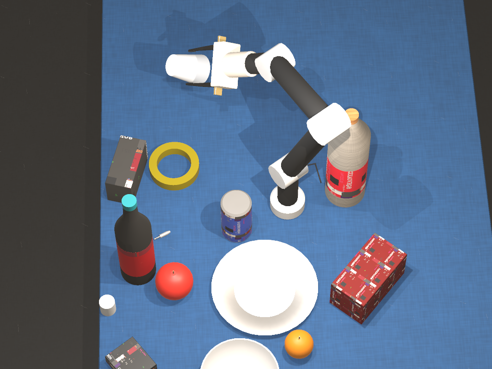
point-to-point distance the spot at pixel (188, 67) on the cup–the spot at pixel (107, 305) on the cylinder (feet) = 2
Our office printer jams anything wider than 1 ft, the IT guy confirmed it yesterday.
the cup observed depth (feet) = 12
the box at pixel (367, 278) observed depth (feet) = 11
